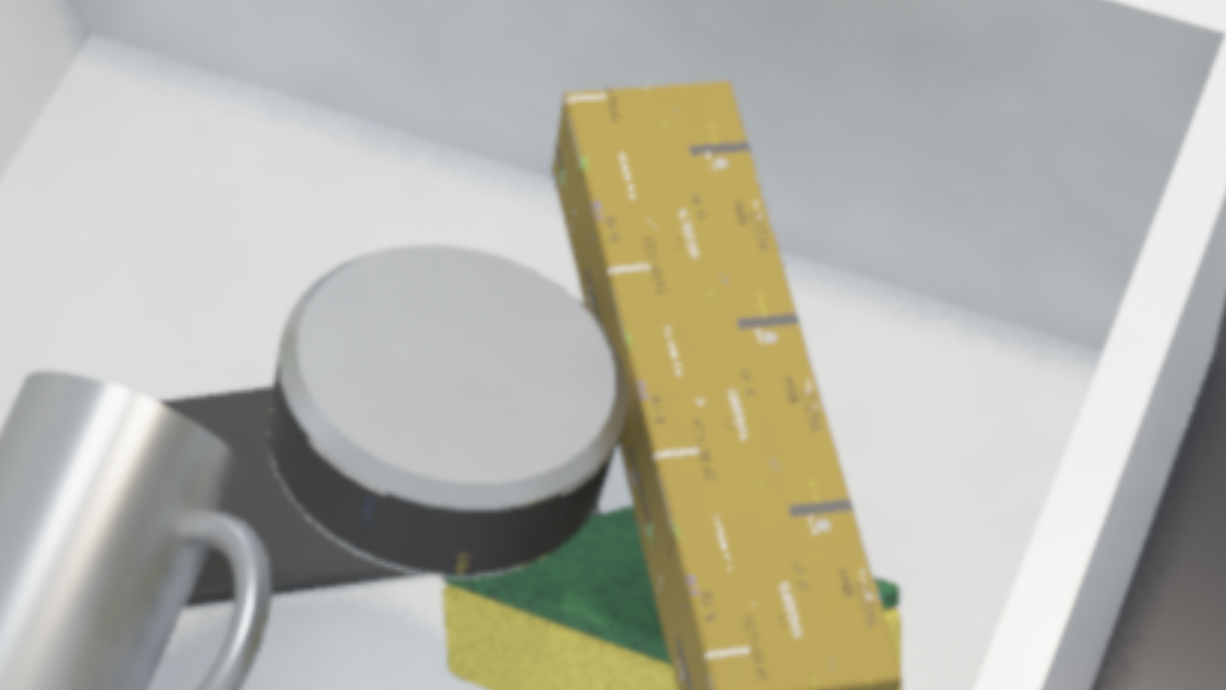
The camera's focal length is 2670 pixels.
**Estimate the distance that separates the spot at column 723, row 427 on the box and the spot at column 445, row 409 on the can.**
Straight line: 0.067 m.

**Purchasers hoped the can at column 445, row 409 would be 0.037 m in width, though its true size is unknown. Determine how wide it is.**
Close to 0.083 m.

